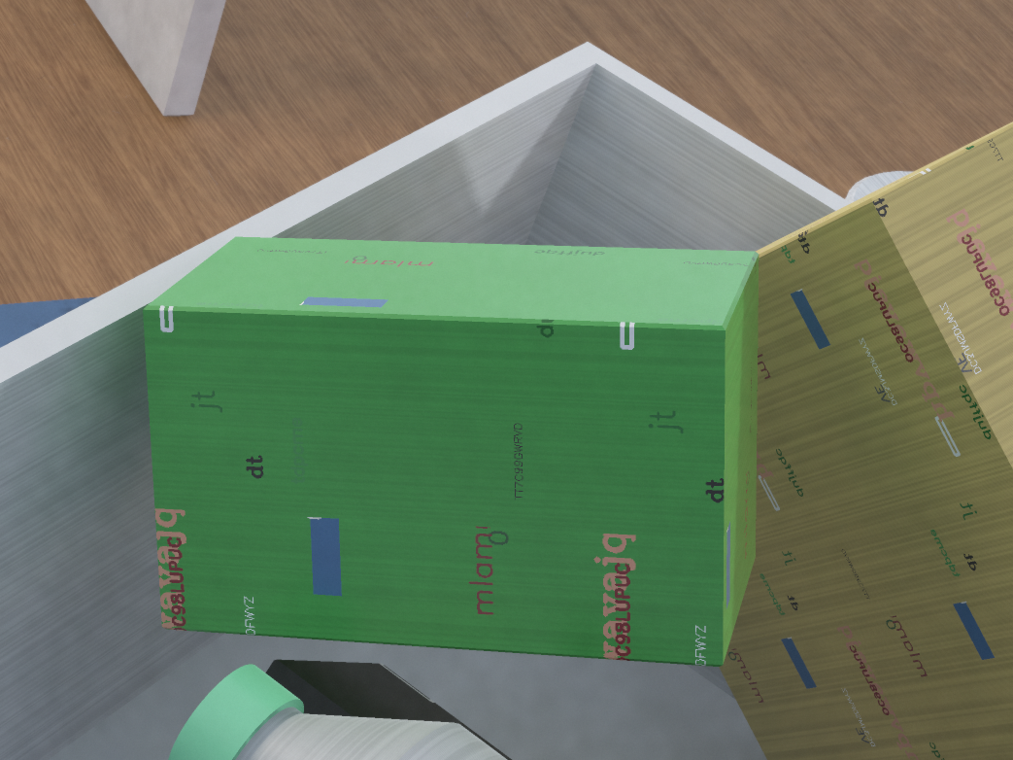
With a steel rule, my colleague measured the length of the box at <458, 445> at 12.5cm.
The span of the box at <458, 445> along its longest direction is 12.5cm.
